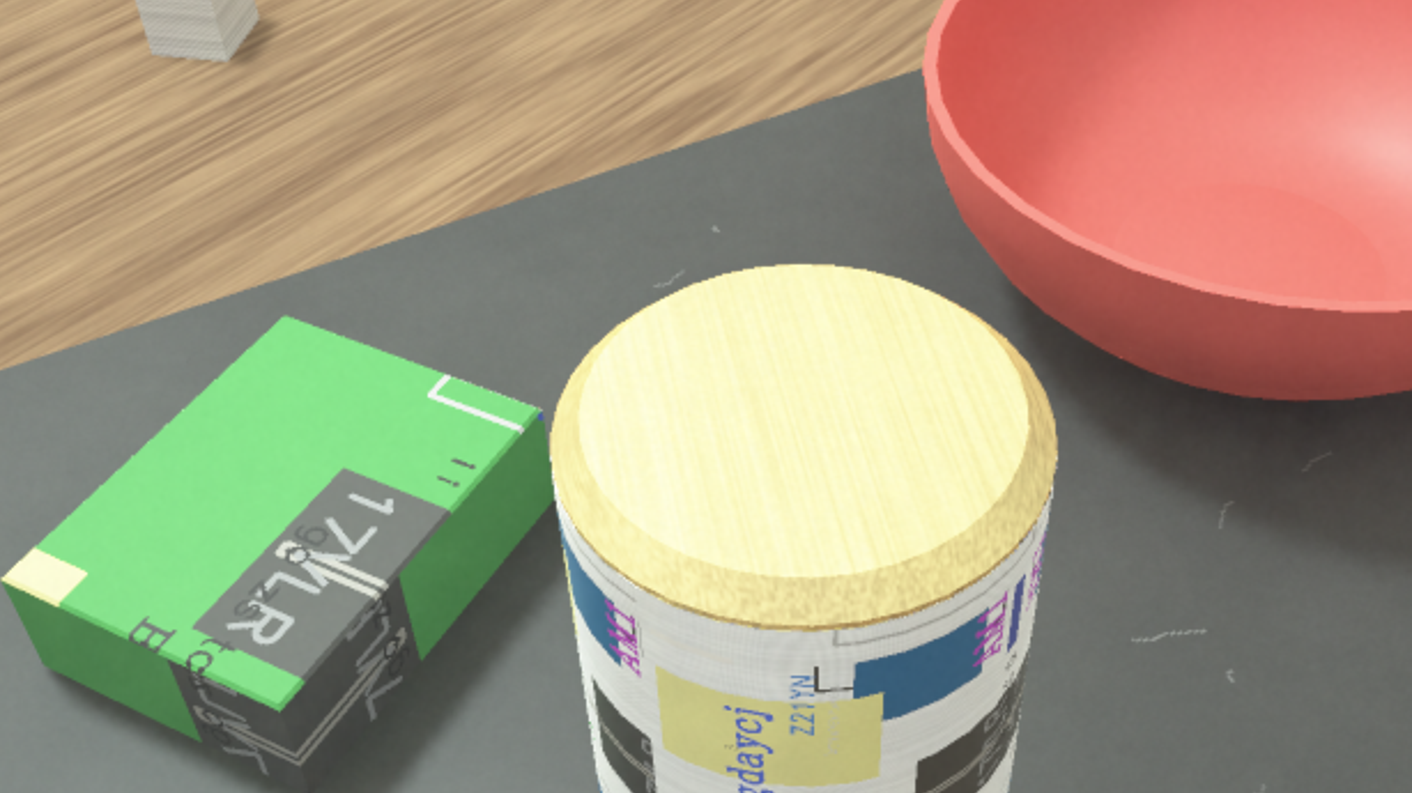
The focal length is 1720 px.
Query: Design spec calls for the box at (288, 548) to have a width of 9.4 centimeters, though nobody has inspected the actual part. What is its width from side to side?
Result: 9 centimeters.
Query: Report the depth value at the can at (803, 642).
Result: 20.4 centimeters.
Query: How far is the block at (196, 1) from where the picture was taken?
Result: 49.9 centimeters.
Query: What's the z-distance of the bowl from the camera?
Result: 45.2 centimeters.
